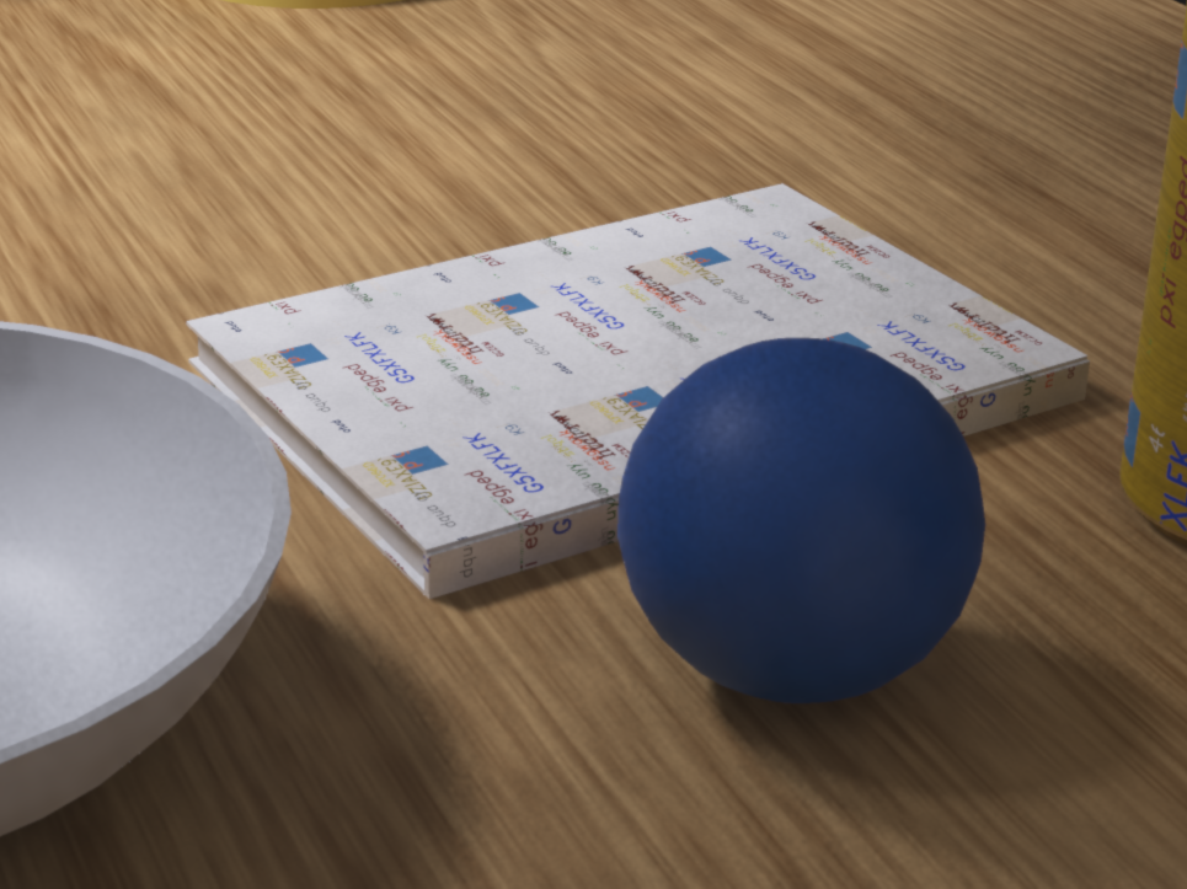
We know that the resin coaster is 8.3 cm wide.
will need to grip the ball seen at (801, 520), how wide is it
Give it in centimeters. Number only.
6.5

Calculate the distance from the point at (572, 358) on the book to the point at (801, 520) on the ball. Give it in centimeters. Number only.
14.7

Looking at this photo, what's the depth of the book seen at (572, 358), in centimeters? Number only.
53.9

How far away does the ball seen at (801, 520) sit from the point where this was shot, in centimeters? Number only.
39.8

